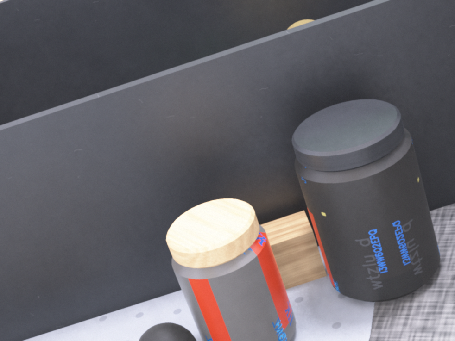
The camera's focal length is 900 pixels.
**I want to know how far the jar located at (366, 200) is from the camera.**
Roughly 0.561 m from the viewpoint.

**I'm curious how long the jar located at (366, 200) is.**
It's about 0.134 m long.

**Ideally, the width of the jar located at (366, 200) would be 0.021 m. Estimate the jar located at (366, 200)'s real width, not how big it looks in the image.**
Around 0.075 m, I'd say.

